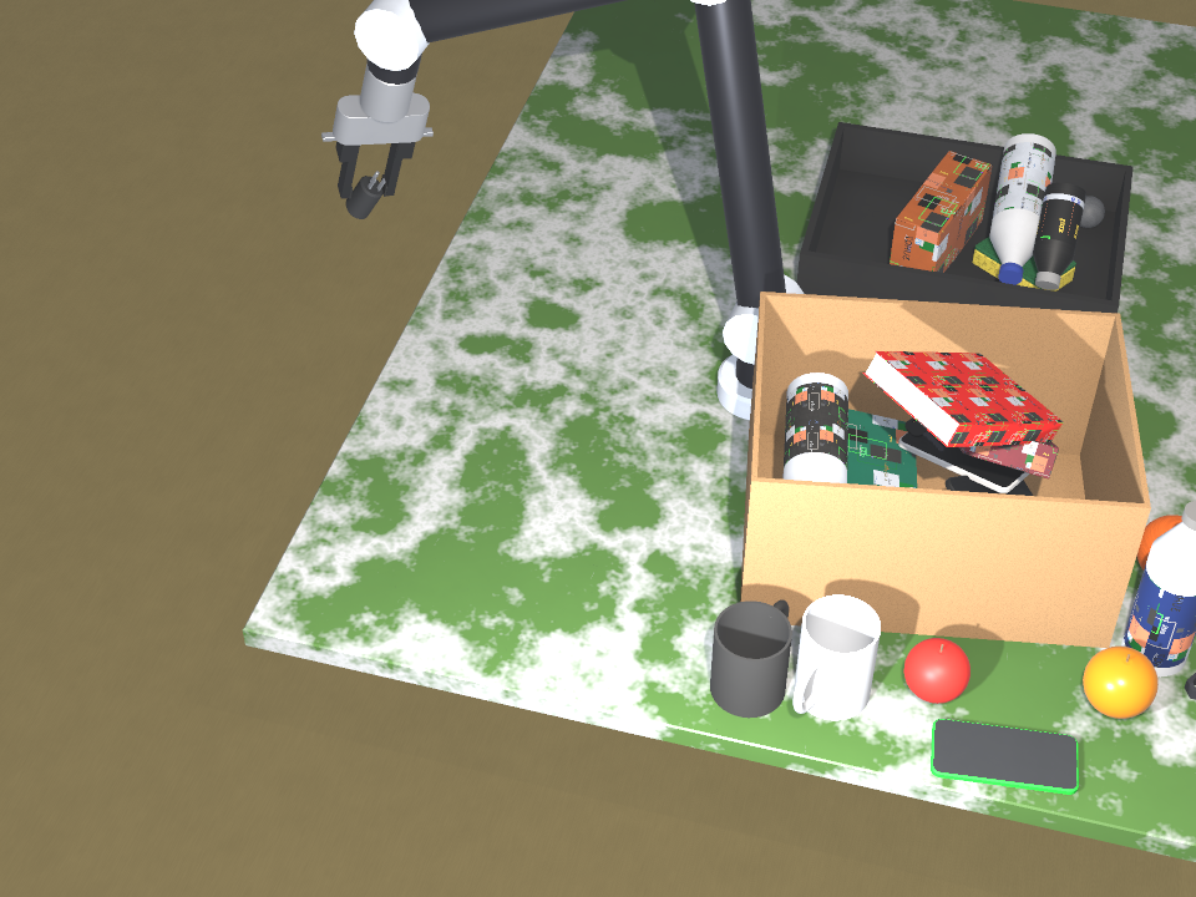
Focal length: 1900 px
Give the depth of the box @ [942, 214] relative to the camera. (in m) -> Roughly 2.44 m
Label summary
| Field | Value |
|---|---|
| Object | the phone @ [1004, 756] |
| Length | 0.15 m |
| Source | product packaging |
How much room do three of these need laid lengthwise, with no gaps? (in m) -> 0.45 m
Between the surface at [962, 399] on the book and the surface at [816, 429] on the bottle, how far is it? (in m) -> Roughly 0.18 m
